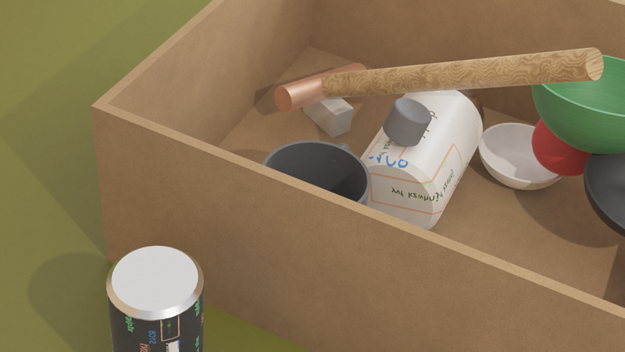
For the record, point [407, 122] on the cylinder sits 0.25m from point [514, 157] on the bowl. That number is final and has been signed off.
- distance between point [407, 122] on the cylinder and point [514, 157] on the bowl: 0.25m
